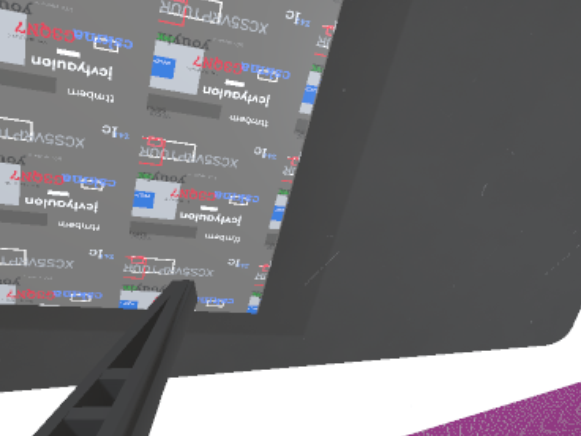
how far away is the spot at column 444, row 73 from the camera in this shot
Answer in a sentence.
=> I'd say 29.1 centimeters.
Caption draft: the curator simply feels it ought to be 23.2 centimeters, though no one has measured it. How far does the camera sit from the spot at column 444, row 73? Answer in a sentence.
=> It's about 29.1 centimeters away.
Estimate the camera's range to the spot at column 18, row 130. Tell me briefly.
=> Approximately 24.9 centimeters.
